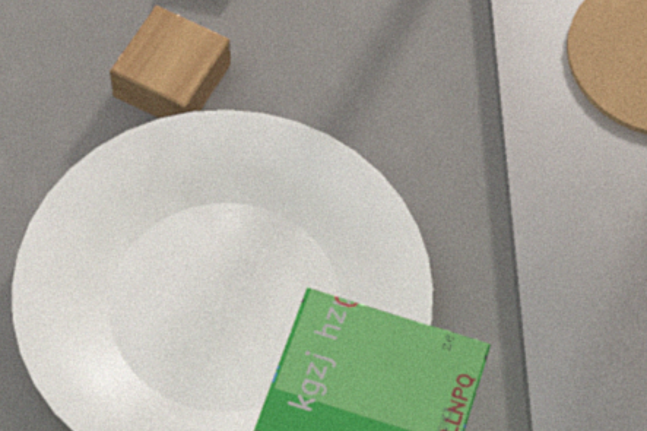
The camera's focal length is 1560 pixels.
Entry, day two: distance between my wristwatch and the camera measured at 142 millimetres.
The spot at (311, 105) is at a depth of 760 millimetres.
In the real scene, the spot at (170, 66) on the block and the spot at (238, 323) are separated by 129 millimetres, point to point.
